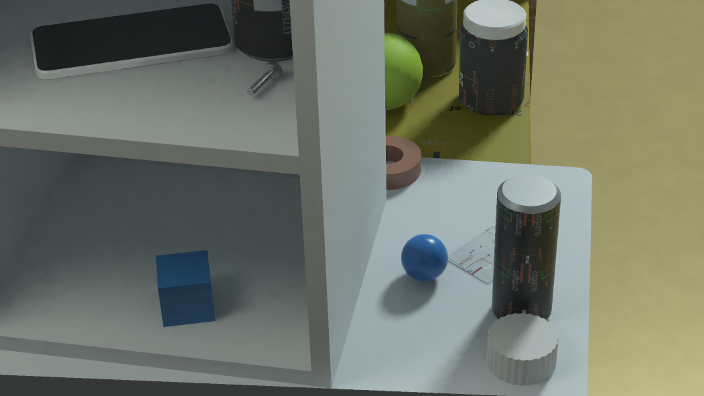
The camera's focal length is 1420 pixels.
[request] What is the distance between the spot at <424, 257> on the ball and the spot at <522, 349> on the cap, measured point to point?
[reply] It's about 0.139 metres.
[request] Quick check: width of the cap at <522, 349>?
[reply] The cap at <522, 349>: about 0.058 metres.
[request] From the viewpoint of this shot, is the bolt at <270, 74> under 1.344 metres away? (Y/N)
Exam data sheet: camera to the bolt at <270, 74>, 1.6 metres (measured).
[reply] N
